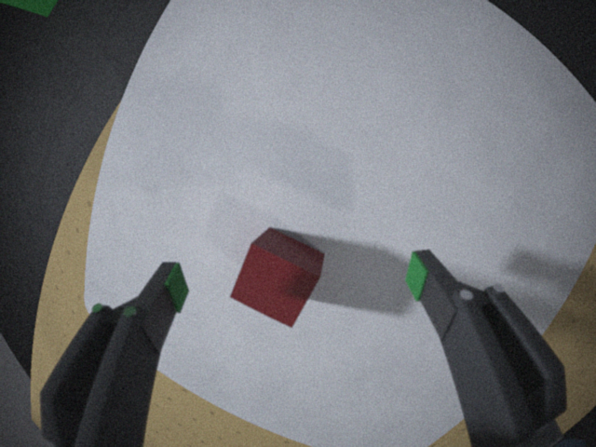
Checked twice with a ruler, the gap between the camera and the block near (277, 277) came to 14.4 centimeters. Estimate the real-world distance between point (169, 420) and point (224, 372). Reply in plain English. It comes to 17.1 centimeters.
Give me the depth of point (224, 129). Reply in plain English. The camera is 17.1 centimeters from point (224, 129).
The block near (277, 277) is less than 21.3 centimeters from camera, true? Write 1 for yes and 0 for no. 1
